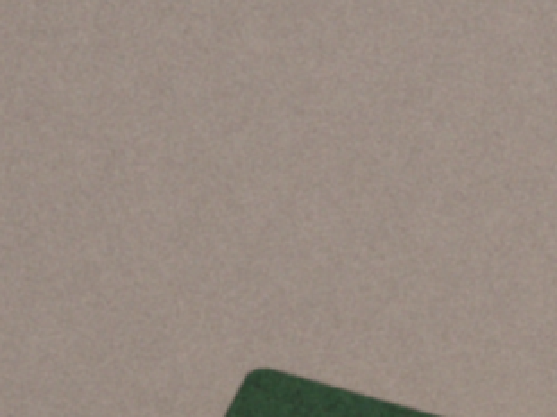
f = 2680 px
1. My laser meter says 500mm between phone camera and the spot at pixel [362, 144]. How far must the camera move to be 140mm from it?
360mm
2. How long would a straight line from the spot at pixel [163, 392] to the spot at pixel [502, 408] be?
57mm
